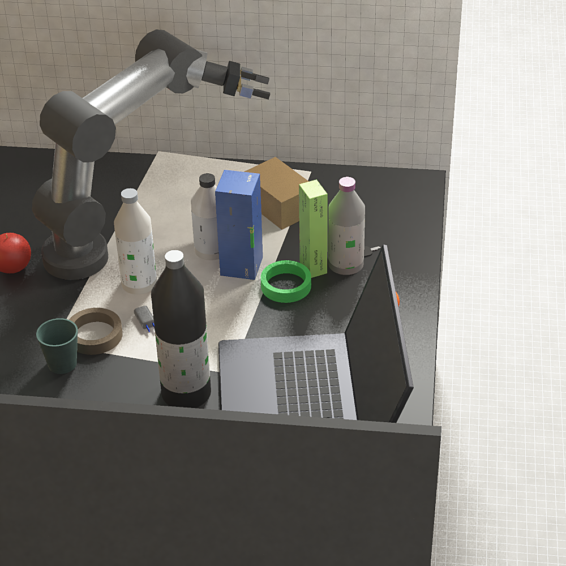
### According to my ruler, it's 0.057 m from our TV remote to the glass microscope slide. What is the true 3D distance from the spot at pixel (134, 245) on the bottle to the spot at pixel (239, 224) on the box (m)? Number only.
0.2

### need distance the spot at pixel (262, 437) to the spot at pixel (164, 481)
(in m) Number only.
0.2

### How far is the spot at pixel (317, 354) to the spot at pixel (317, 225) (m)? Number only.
0.26

